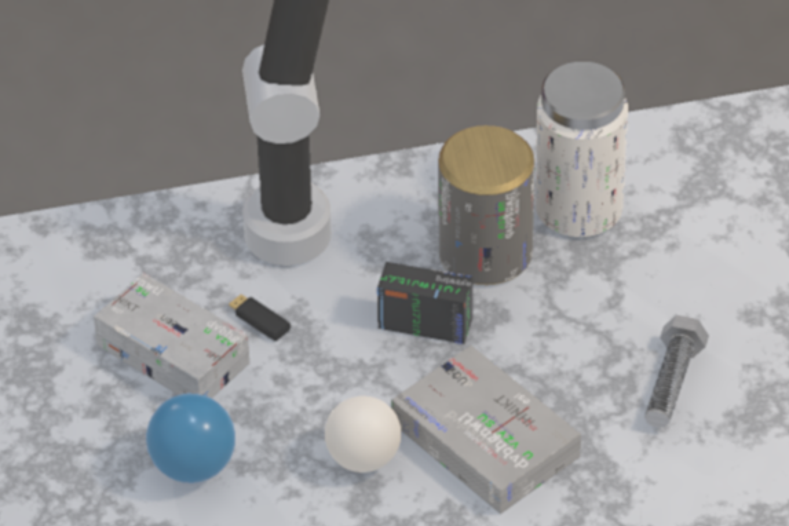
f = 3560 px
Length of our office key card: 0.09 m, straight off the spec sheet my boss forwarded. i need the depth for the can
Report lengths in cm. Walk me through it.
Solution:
True size ≈ 12.5 cm
Edge pixels: (486, 125), (486, 284)
Size in the image = 284 - 125 = 159 px
Distance from the camera = focal length × true size / size in the image = 3560 × 12.5 / 159 = 279.9 cm
